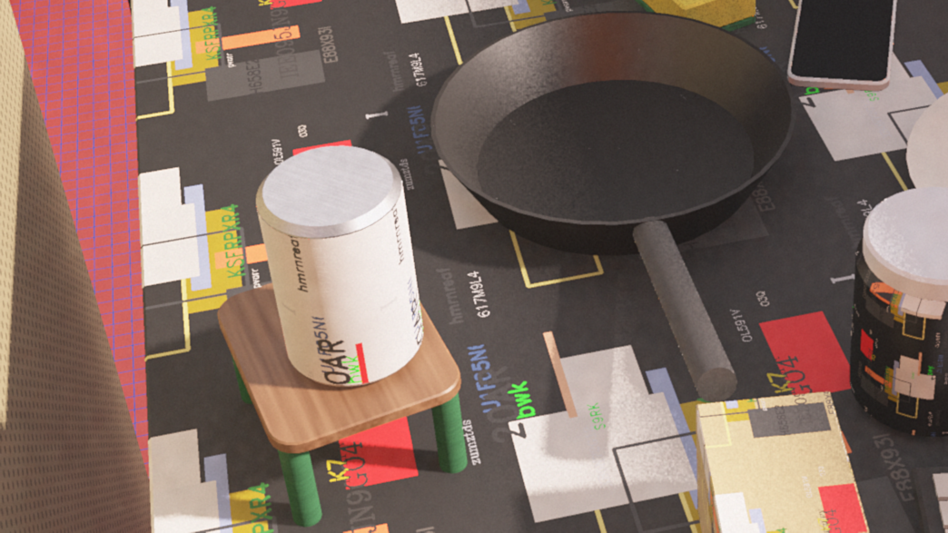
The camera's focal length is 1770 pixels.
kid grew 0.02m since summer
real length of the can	0.126m
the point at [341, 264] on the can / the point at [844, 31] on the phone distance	0.533m
